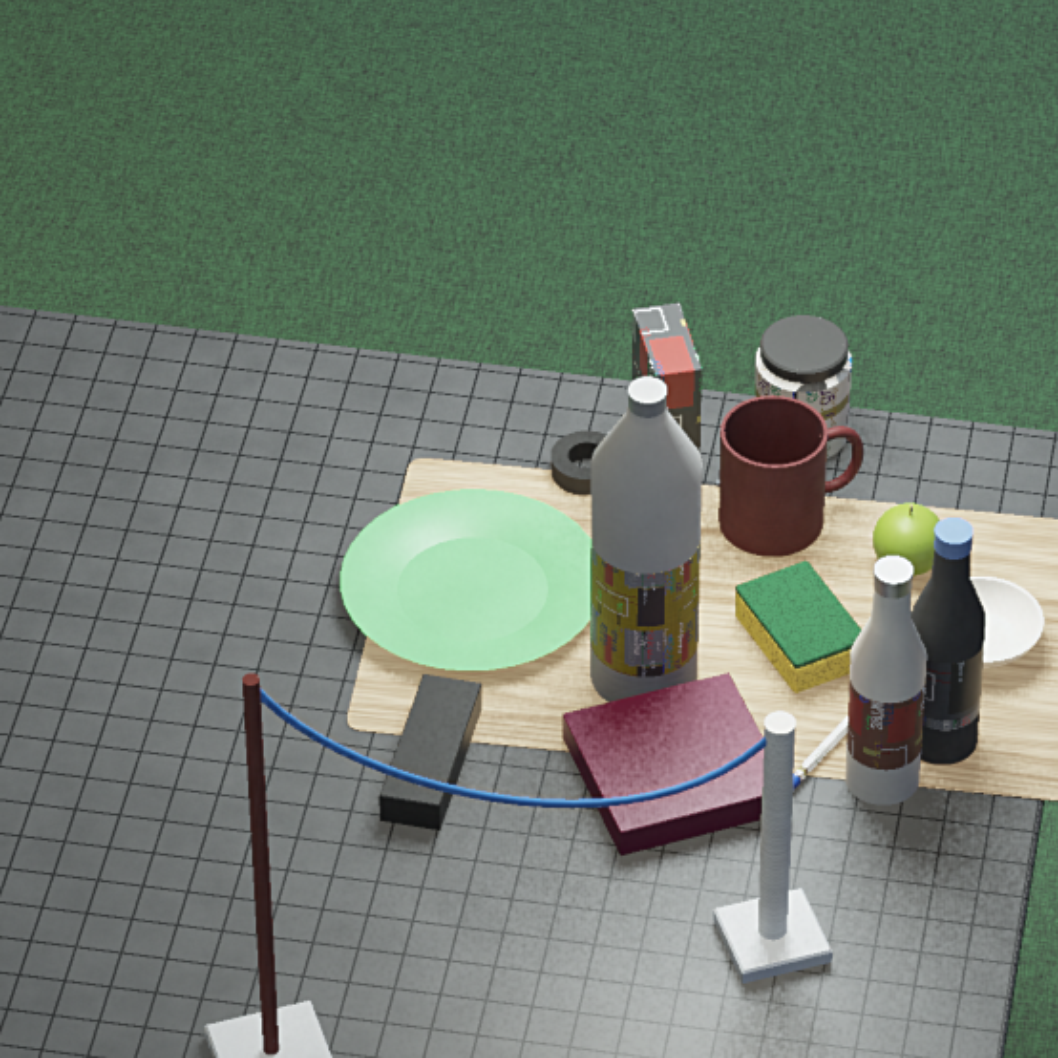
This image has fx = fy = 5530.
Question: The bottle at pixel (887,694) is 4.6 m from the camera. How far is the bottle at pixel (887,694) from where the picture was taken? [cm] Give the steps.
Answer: Depth = 460.0 cm (as stated)
No estimate is needed, so the answer is 460.0 cm.
